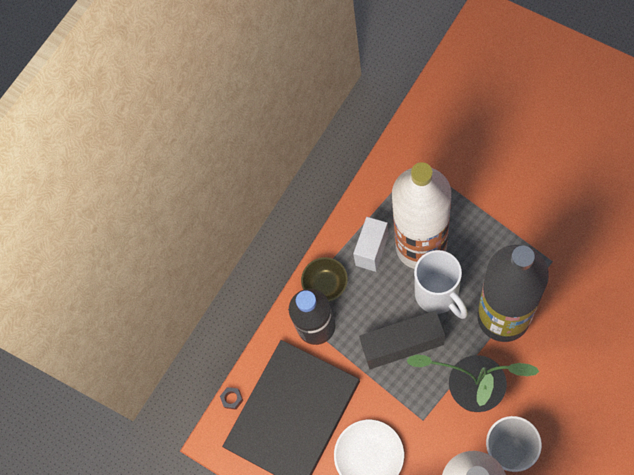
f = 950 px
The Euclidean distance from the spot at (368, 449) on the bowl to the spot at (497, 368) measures 1ft.
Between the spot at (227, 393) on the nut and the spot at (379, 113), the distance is 3ft.
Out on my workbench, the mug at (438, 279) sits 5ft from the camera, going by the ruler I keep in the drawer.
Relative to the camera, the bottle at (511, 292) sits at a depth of 4ft.
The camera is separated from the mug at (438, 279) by 5ft.
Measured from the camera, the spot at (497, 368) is 4ft away.
